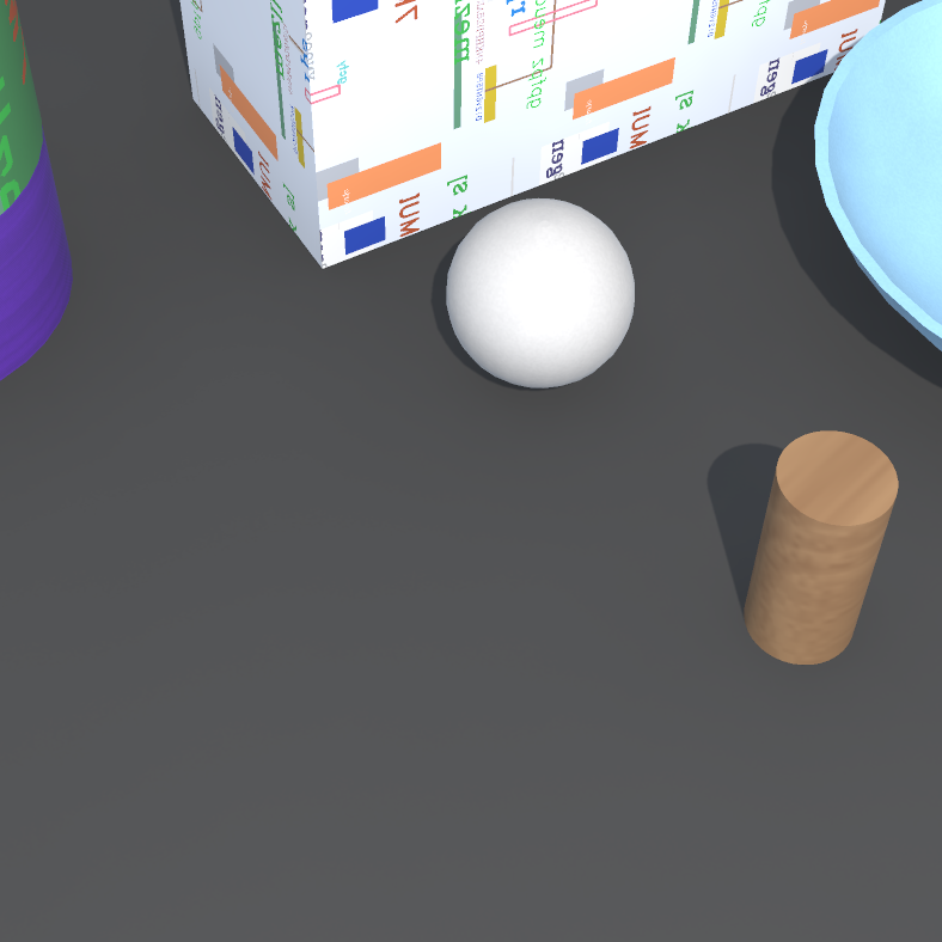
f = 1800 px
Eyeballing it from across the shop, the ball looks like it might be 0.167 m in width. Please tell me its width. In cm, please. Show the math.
Depth ≈ 37.0 cm
Endpoints: (447, 293), (634, 293)
Span in the image = 634 - 447 = 187 px
Real span = depth × span in the image / focal length = 37.0 × 187 / 1800 = 3.8 cm
